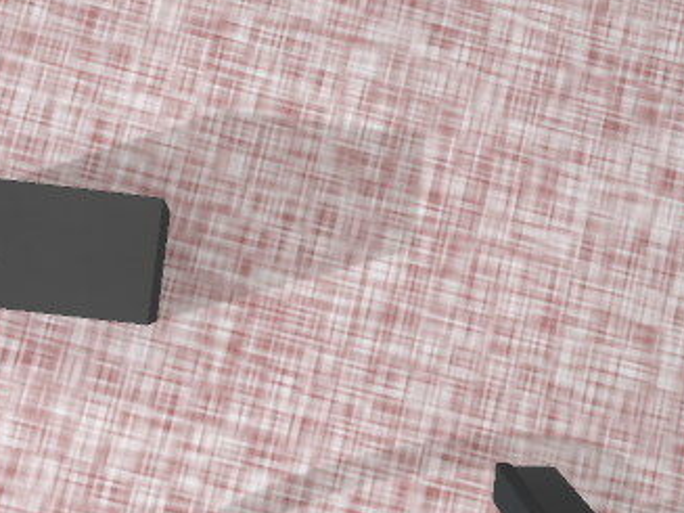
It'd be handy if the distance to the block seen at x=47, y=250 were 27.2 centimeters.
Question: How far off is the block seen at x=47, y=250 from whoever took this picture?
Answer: 22.3 centimeters

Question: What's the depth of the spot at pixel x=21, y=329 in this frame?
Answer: 25.8 centimeters

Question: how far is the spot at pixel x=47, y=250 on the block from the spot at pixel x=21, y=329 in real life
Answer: 5.2 centimeters

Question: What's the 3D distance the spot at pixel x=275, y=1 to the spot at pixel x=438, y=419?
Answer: 17.5 centimeters

